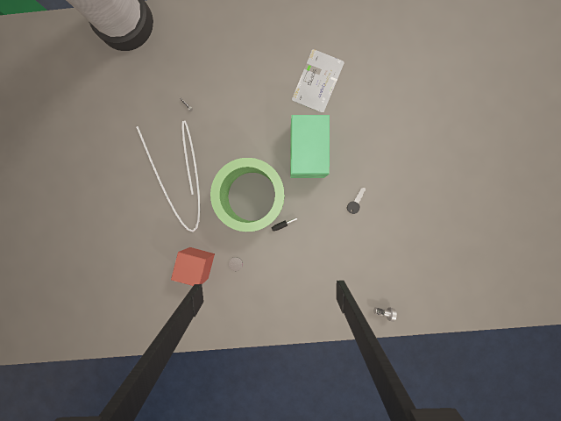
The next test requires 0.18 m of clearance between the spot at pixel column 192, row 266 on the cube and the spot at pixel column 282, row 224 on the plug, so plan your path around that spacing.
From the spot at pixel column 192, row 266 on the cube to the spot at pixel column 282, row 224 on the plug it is 0.14 m.
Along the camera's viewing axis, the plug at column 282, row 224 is 0.34 m out.
